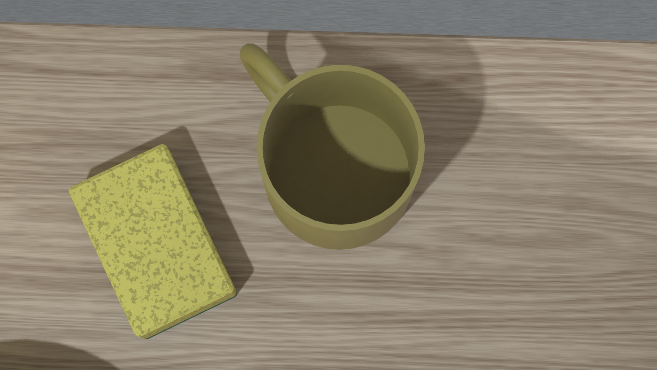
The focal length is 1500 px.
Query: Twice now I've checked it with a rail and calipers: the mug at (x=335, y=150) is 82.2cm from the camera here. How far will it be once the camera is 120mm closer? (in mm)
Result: 702mm
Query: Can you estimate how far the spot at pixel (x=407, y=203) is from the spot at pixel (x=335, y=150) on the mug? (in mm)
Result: Approx. 63mm
